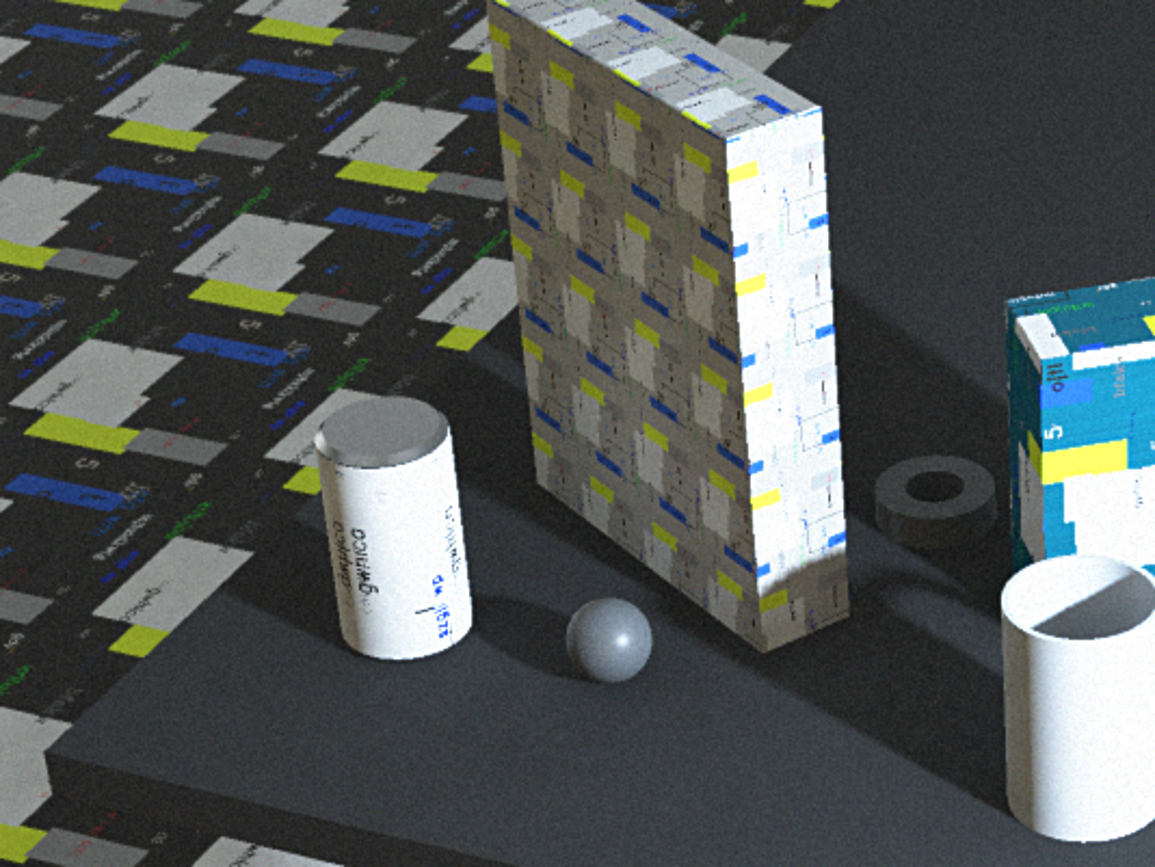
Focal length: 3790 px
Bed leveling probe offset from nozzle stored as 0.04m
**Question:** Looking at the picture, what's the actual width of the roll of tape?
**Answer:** 0.06m.

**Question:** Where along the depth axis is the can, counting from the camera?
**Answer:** 1.87m.

